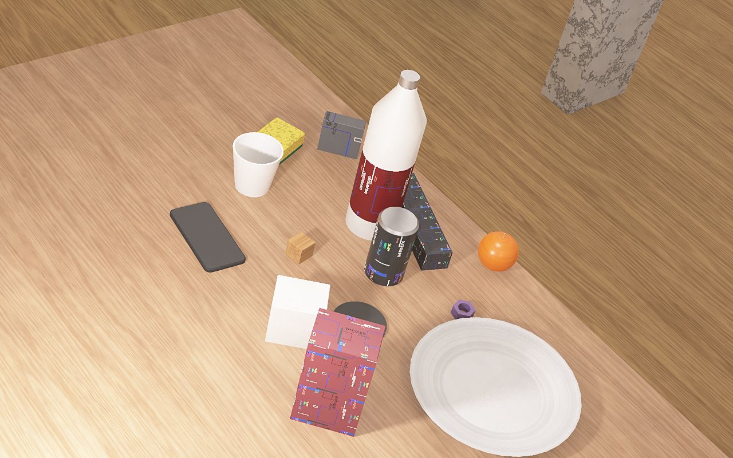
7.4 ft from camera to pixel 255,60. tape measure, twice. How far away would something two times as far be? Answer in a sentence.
That would be 14.8 ft.
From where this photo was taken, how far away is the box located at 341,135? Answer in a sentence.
That's 6.8 ft.
